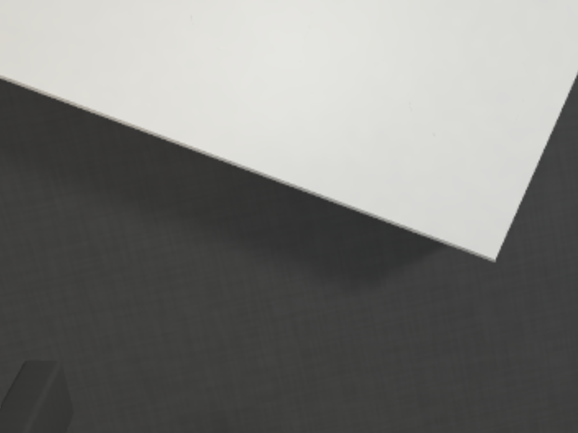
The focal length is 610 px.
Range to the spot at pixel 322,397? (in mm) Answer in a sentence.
The distance from the camera to the spot at pixel 322,397 is 181 millimeters.
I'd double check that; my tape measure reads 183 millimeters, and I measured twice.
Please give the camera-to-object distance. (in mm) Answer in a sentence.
The spot at pixel 322,397 has a depth from the camera of 183 millimeters.
